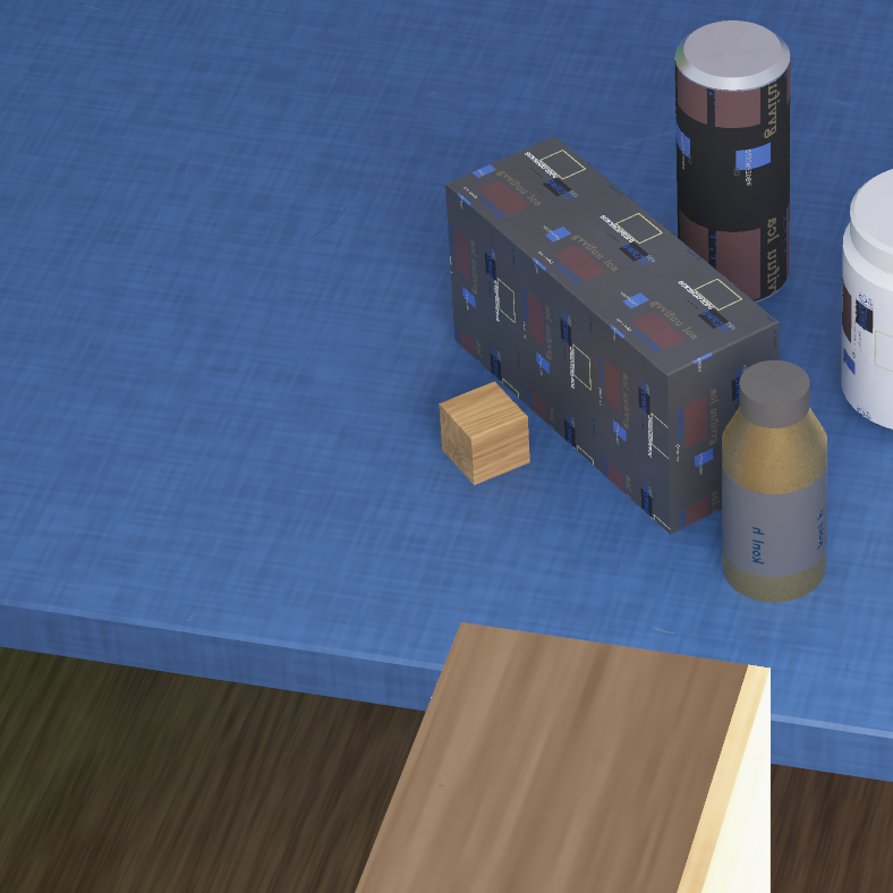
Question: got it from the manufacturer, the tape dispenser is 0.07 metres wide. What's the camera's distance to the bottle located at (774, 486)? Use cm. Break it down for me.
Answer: Physical span ≈ 4.5 cm
Edges: (722, 481), (826, 481)
Apparent span = 826 - 722 = 104 px
Focal length ≈ 4310 px
Depth = focal length × physical span / apparent span = 4310 × 4.5 / 104 = 186.5 cm
